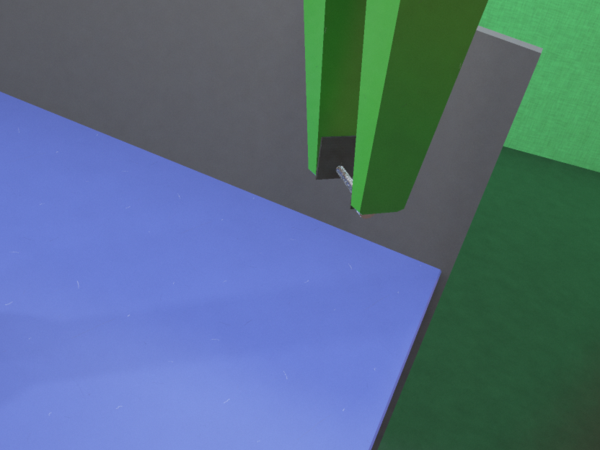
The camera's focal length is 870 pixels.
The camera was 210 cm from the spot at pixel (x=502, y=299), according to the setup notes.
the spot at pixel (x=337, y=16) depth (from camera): 21.4 cm
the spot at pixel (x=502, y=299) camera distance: 210 cm
